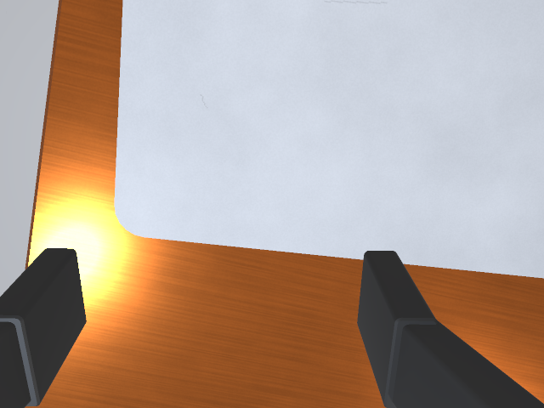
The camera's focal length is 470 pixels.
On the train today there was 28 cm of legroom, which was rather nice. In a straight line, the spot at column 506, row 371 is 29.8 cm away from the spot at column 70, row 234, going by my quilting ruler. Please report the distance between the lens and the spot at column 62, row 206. approx. 27.1 cm
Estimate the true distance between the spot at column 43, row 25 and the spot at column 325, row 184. approx. 113.1 cm
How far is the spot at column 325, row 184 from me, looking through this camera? approx. 27.7 cm
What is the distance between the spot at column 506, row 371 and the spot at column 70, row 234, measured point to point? 29.8 cm
